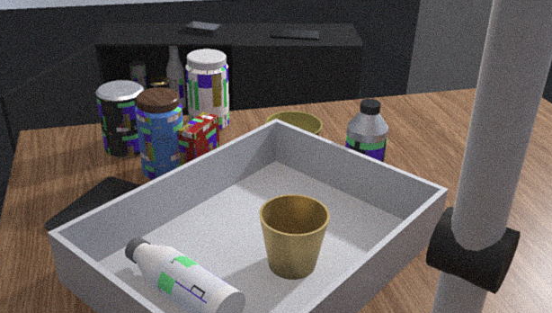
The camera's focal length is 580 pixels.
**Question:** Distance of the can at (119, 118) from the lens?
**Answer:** ~909mm

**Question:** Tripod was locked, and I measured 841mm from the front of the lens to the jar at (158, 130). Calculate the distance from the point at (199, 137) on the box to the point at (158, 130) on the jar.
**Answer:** ~61mm

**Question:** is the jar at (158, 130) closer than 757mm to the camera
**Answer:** no

